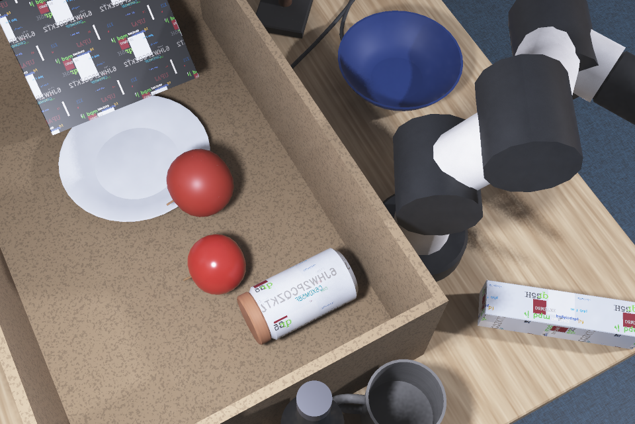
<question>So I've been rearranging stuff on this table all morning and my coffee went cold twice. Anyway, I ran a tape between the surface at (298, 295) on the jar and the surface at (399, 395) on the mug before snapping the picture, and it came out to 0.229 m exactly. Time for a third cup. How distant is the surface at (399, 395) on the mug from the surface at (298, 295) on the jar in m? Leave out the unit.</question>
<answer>0.229</answer>
